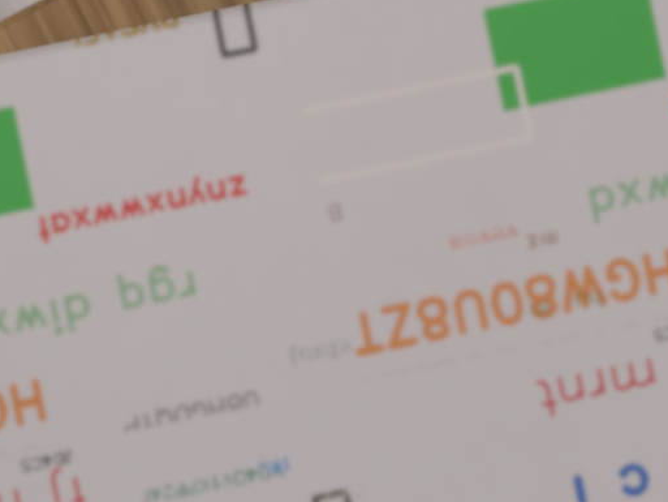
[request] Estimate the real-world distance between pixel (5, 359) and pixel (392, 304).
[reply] Straight line: 3.5 centimetres.
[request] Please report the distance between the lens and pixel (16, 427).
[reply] It's about 22 centimetres away.
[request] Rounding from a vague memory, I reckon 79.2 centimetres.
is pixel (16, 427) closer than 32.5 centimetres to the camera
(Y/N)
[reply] Y.
